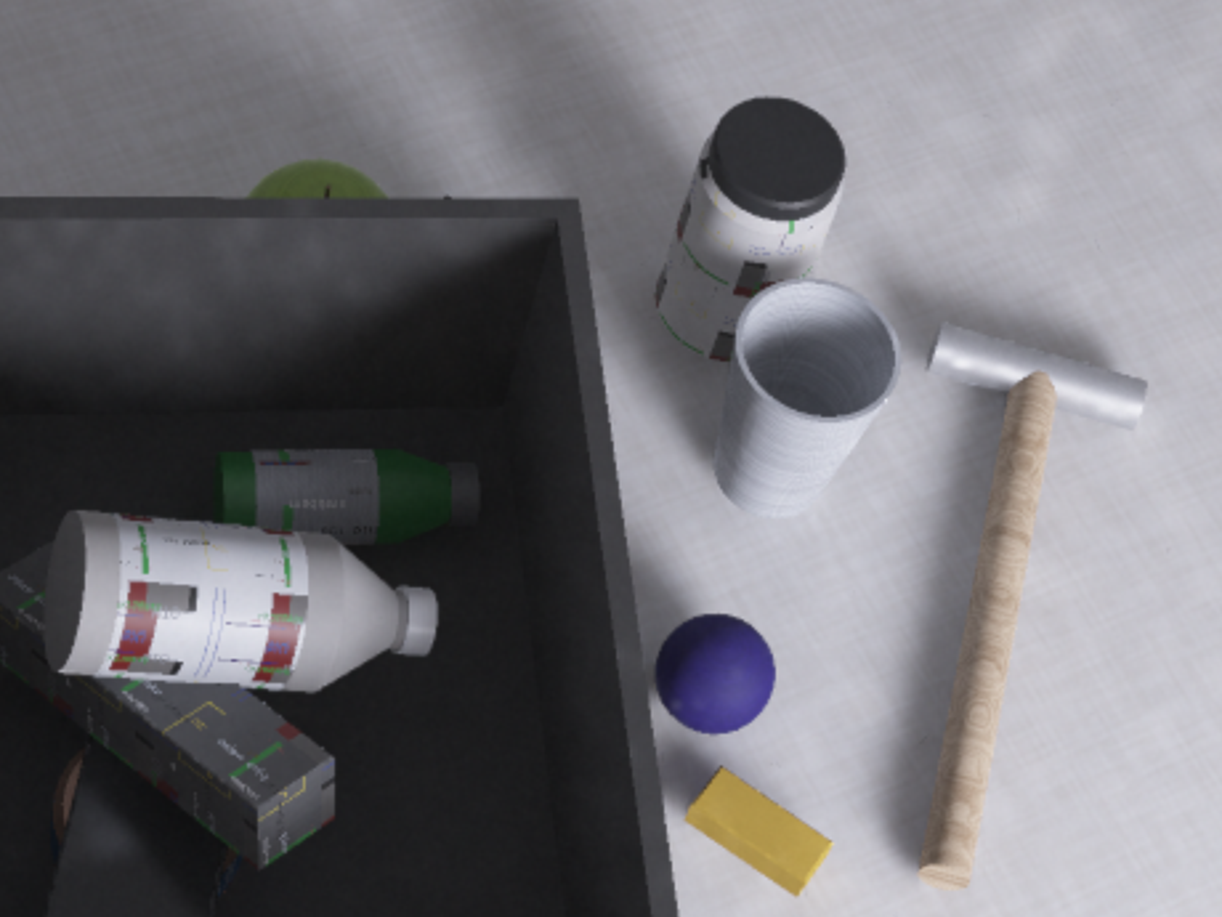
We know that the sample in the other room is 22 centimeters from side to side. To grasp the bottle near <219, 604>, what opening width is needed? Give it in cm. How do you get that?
Distance ≈ 157.8 cm
Edges: (234, 681), (247, 528)
Apparent size = √((247 − 234)² + (681 − 528)²) = 154 px
Focal length ≈ 3680 px
Actual size = distance × apparent size ÷ focal length = 157.8 × 154 ÷ 3680 = 6.6 cm
